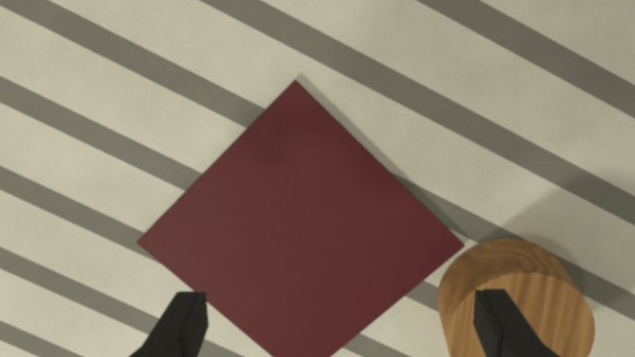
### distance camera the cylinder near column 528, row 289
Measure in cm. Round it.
~23 centimeters

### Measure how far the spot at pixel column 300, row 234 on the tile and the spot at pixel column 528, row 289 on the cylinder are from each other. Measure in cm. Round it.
~9 centimeters

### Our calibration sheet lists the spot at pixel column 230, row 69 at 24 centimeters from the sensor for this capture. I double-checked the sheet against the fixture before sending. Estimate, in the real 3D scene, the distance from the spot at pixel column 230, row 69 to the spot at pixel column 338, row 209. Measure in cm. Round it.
~7 centimeters

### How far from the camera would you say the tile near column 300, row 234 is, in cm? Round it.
~26 centimeters

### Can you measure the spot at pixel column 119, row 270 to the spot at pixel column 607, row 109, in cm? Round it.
~21 centimeters

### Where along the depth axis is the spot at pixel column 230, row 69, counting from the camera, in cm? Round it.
24 centimeters

